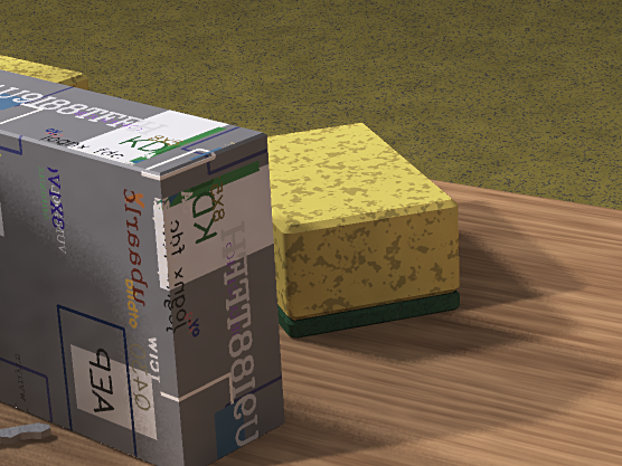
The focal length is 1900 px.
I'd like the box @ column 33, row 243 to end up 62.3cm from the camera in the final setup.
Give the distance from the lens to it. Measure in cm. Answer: ~53.9 cm
